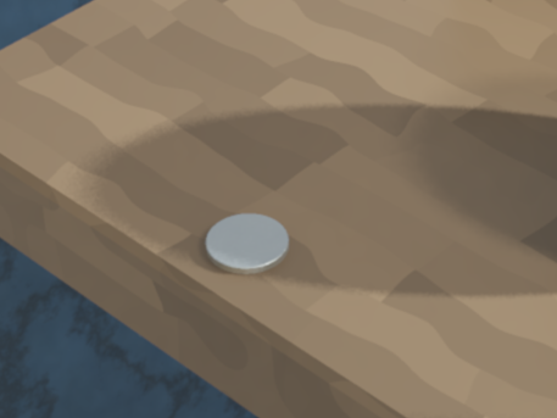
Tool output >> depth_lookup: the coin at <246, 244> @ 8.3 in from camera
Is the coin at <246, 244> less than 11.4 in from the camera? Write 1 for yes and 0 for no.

1

